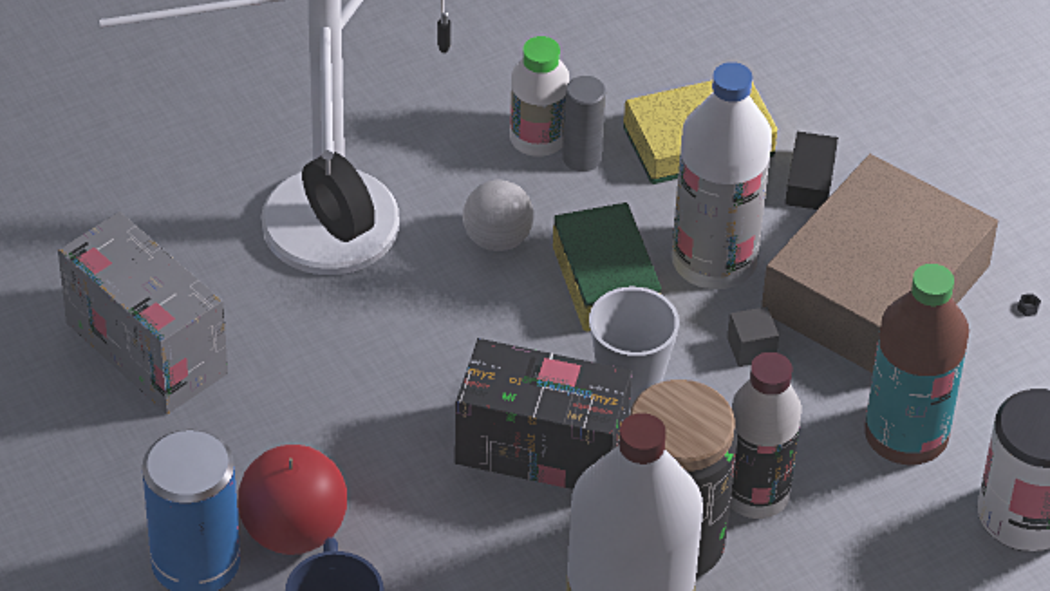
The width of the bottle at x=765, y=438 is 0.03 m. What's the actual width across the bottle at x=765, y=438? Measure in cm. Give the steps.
Physical span ≈ 3.0 cm (as stated)
There's nothing to calculate: the width is 3.0 cm.
